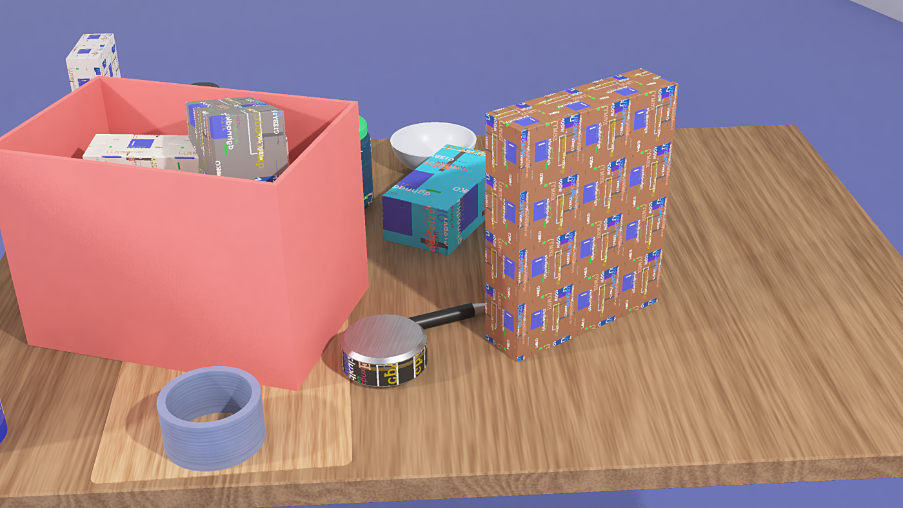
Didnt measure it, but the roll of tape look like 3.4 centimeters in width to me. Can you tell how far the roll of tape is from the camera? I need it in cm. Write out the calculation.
Physical size ≈ 8.9 cm
Edges: (159, 425), (263, 412)
Size in the image = √((263 - 159)² + (425 - 412)²) = 105 px
Focal length ≈ 1130 px
Distance = focal length · physical size / size in the image = 1130 · 8.9 / 105 = 95.8 cm
